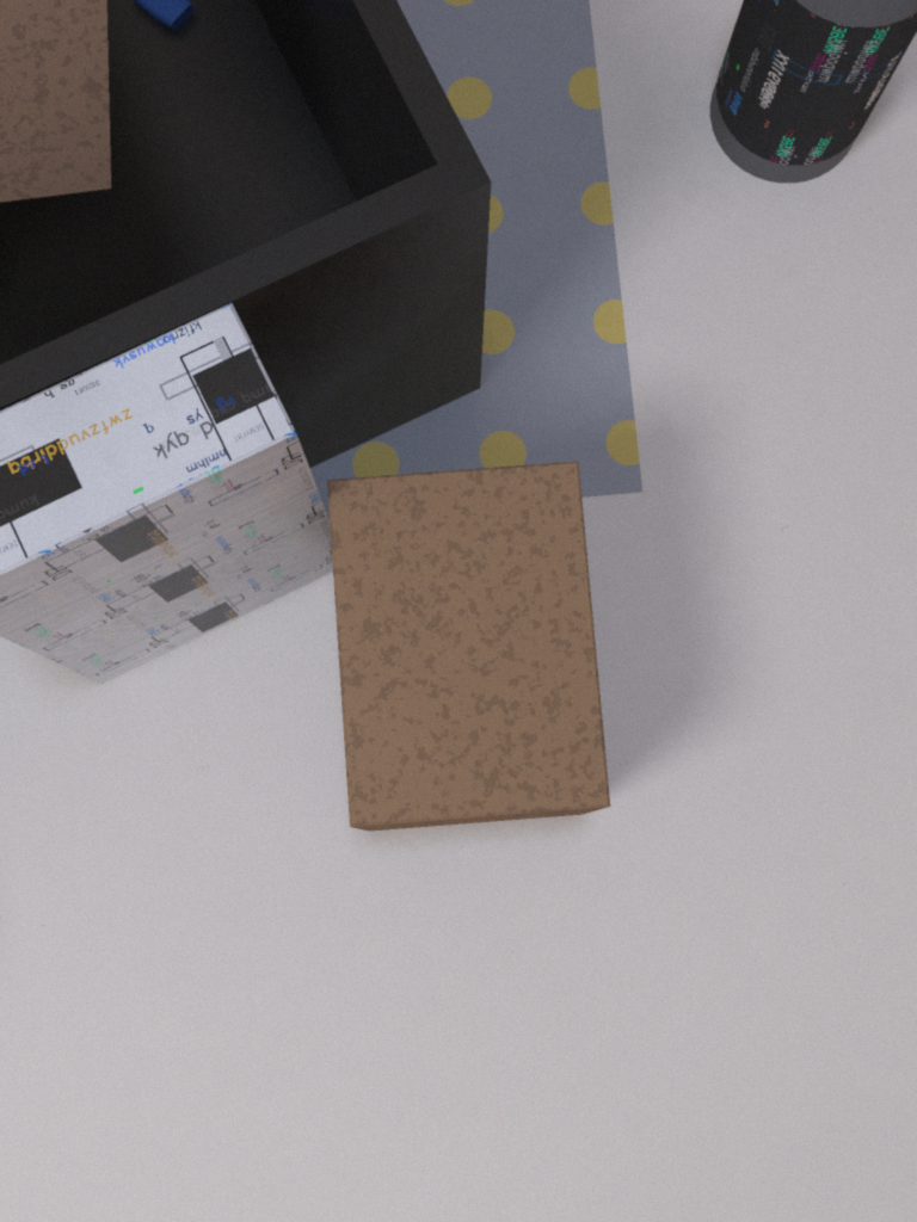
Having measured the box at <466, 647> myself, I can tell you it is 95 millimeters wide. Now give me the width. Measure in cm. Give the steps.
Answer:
Real size: about 9.5 cm, as given
There's nothing to calculate: the width is 9.5 cm.
